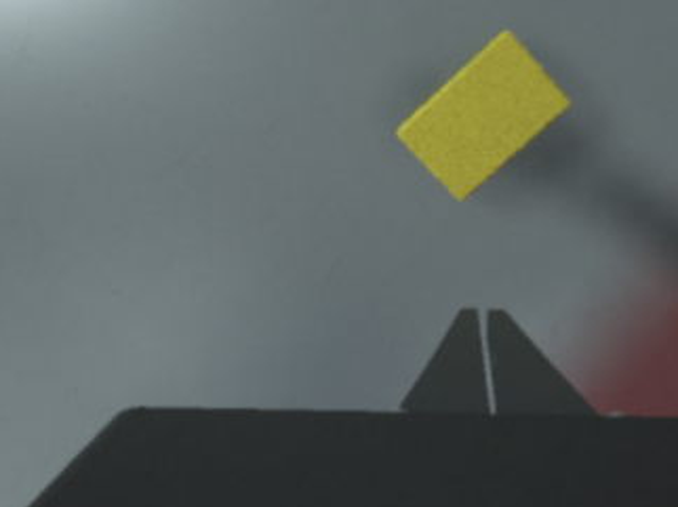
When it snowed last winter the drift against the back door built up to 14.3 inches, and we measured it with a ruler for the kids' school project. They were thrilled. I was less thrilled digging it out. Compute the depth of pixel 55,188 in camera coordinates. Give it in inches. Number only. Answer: 17.2
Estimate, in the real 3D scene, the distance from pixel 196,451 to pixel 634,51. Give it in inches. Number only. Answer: 14.4
